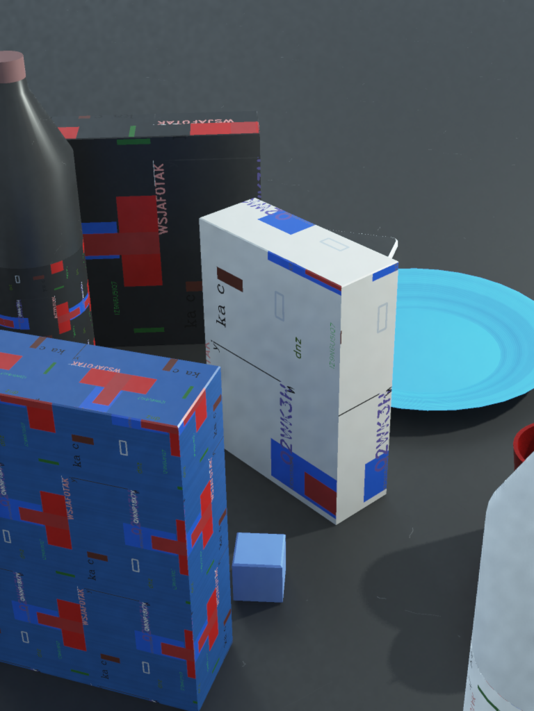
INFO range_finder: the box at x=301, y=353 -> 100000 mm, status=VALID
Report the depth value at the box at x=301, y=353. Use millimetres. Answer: I think there's been a mix-up: it looks like 791 mm, not 100000 mm.
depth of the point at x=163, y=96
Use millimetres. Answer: 1707 mm.
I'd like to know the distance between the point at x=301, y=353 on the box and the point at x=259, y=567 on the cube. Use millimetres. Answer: 155 mm.
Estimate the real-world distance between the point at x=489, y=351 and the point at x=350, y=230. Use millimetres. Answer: 303 mm.
